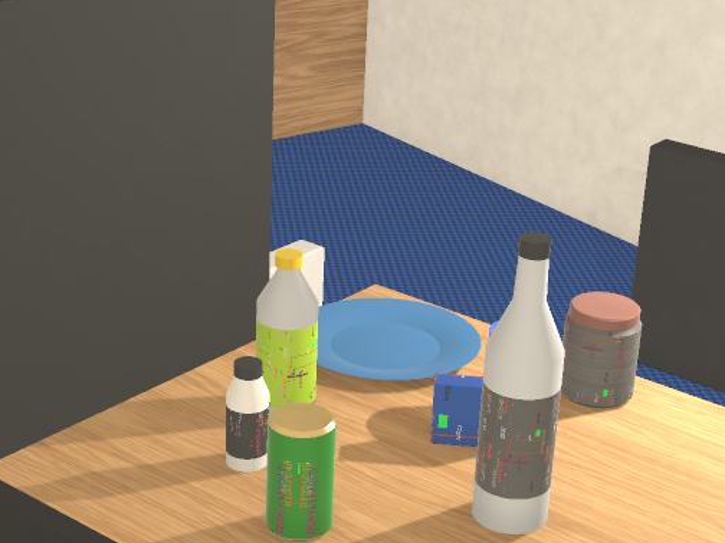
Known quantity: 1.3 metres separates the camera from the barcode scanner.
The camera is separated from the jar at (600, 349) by 1.76 metres.
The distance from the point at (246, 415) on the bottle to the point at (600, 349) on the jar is 0.42 metres.
